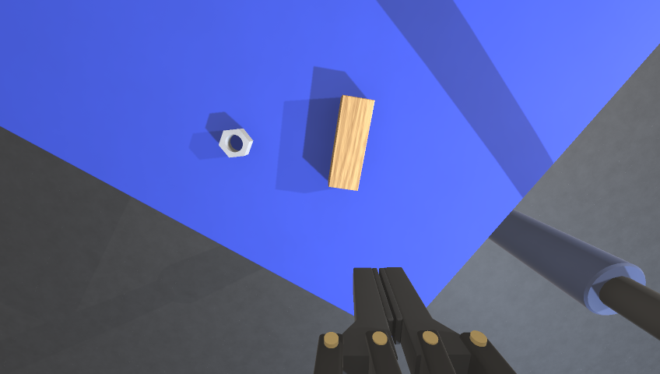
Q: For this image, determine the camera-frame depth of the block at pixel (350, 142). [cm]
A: 28.4 centimetres
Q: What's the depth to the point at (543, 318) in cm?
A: 127.4 centimetres
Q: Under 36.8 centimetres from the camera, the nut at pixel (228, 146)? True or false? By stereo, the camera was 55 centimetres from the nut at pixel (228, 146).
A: false
